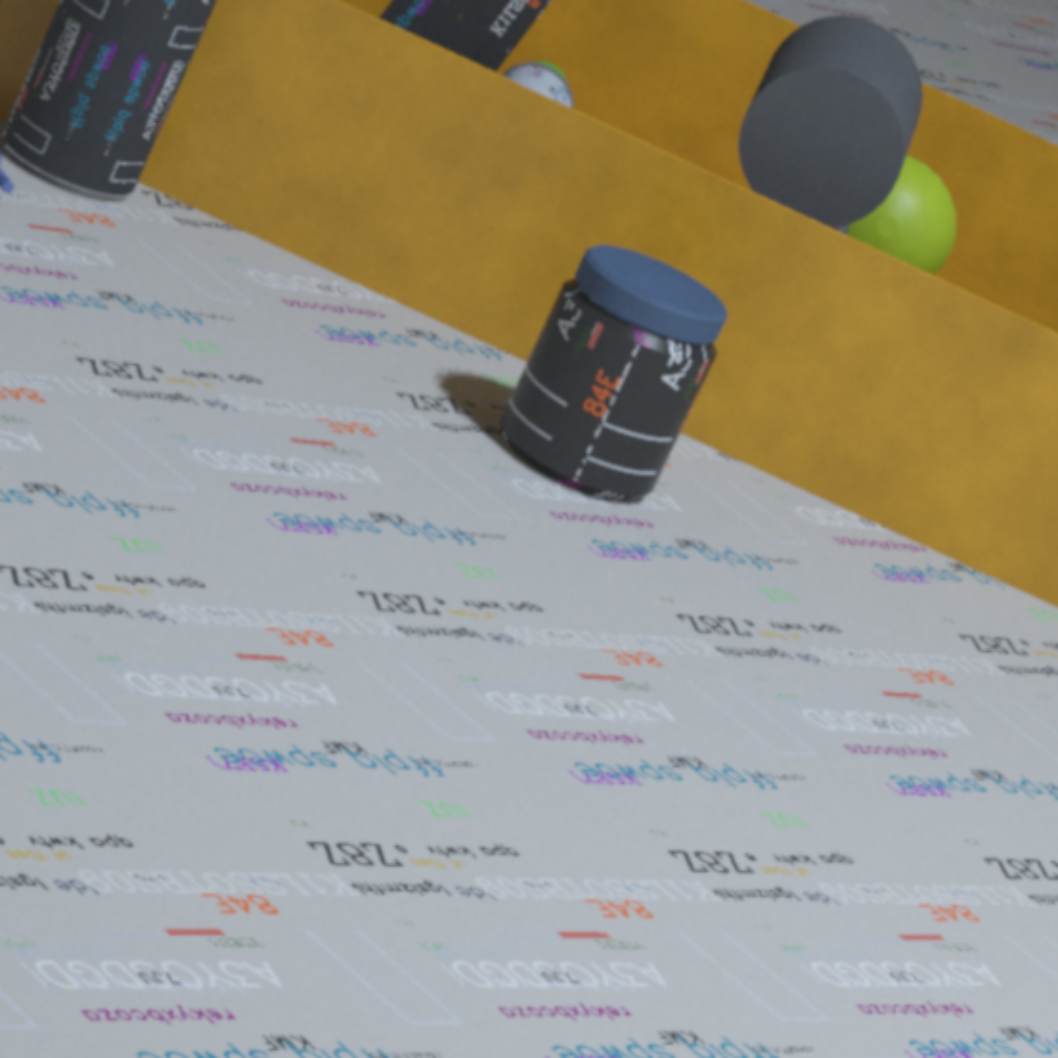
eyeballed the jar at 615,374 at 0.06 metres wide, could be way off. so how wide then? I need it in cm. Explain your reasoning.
Depth ≈ 255.3 cm
Edge pixels: (539, 338), (689, 409)
Size in the image = sqrt((689 - 539)^2 + (409 - 338)^2) = 166 px
Focal length ≈ 5750 px
Actual size = depth * size in the image / focal length = 255.3 * 166 / 5750 = 7.4 cm
